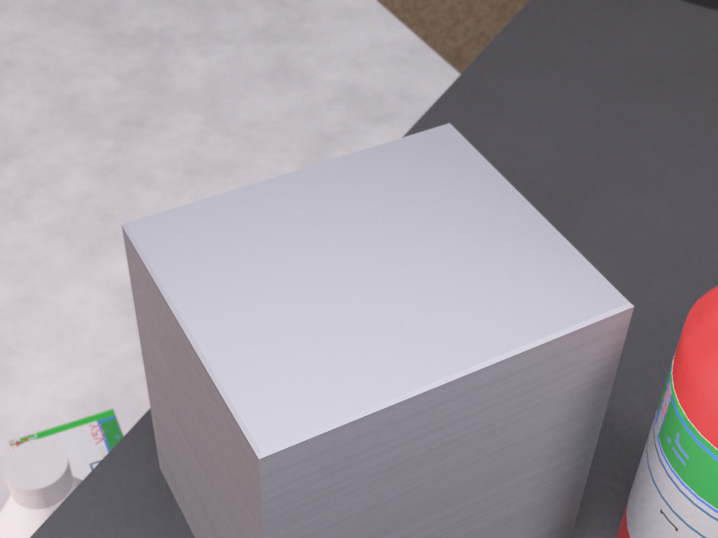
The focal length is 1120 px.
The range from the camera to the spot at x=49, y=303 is 1.05 meters.
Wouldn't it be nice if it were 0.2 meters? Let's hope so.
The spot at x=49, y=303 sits 1.05 meters from the camera.
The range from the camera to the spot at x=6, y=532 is 0.55 meters.
